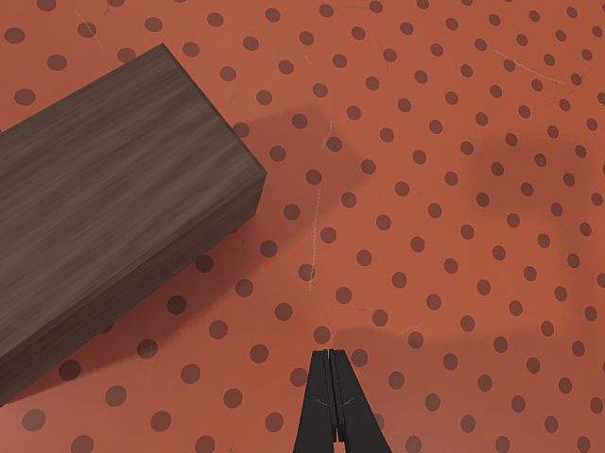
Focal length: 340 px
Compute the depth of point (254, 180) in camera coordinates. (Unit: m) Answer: roughly 0.089 metres
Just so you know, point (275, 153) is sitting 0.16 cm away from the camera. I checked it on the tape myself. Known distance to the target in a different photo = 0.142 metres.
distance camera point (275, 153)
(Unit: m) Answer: It looks closer to 0.157 metres, so I'd double-check that 0.16 cm.
